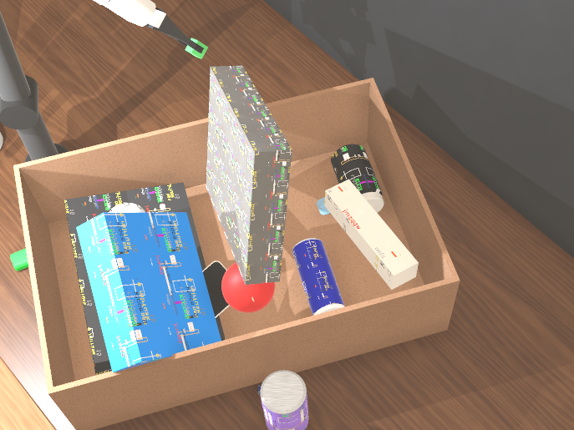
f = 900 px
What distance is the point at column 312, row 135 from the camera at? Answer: 1.57 m
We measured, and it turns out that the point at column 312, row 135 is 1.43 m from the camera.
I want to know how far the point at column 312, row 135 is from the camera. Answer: 1.43 m
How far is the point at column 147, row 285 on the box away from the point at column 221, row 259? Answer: 0.25 m
